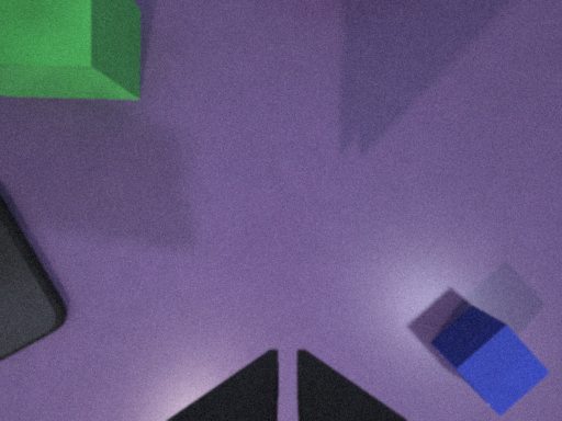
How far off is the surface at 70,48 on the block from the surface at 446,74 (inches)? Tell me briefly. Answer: That's roughly 7 in.
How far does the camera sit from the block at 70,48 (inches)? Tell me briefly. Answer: Maybe 5 in.
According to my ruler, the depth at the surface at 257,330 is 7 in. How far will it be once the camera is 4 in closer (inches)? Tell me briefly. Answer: Going by the figure you gave, it's 3 in.
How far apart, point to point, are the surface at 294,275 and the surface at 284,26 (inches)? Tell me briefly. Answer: It comes to 4 in.
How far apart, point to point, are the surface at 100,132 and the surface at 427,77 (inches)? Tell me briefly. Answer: It comes to 6 in.
